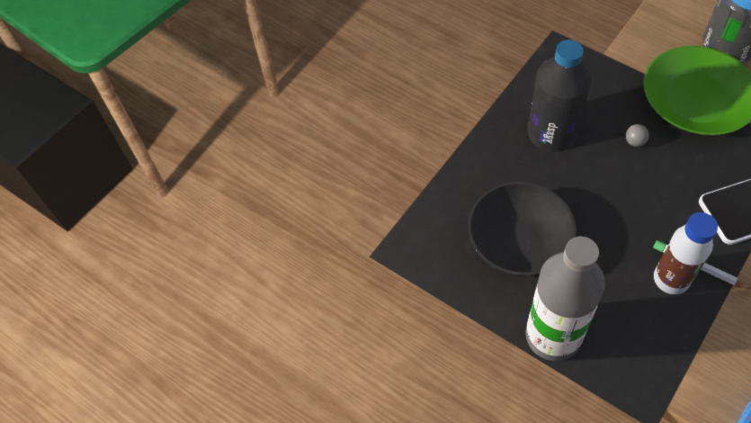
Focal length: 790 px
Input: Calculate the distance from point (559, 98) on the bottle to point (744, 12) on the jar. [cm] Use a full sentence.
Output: Measured point to point, point (559, 98) on the bottle and point (744, 12) on the jar are 28.7 centimetres apart.
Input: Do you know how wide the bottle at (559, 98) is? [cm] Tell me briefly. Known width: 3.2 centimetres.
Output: Measured across, the bottle at (559, 98) comes to 3.2 centimetres.
